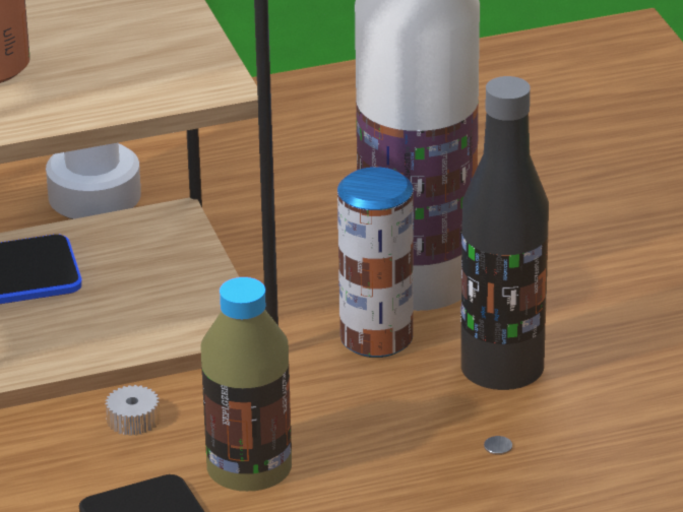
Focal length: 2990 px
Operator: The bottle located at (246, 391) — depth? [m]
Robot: 1.98 metres.
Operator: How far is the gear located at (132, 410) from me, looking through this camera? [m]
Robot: It's roughly 2.08 metres from the lens.
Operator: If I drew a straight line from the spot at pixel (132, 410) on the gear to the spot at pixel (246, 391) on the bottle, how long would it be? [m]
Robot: It comes to 0.13 metres.
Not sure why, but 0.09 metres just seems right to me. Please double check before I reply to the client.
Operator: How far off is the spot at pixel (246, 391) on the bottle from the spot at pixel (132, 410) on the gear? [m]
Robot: About 0.13 metres, straight-line.
